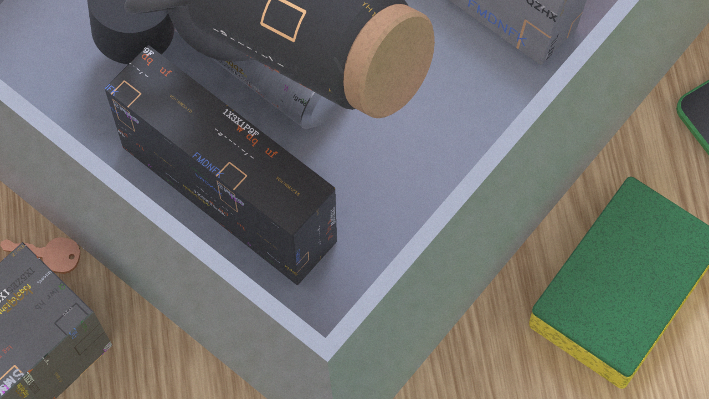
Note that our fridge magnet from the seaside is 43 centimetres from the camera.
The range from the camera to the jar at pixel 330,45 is 87.9 centimetres.
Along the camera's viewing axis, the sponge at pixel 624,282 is 104 centimetres out.
